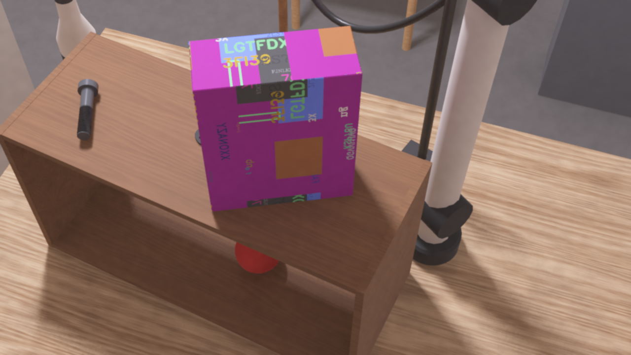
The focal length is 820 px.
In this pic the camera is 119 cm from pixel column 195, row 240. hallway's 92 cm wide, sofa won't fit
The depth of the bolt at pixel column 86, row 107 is 98.8 cm.
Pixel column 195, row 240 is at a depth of 119 cm.
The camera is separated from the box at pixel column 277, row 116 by 80.7 cm.
